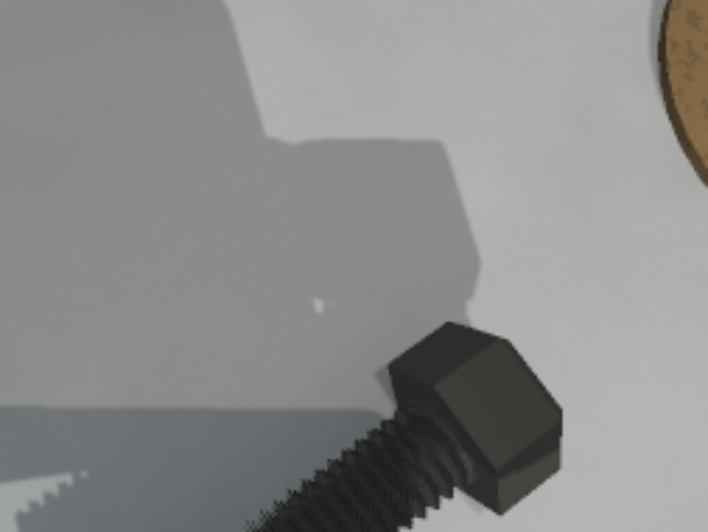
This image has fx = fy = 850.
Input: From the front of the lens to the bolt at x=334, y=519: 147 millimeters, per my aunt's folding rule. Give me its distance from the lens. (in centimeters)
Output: 14.7 cm
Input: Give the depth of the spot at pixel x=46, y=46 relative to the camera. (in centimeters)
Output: 19.4 cm
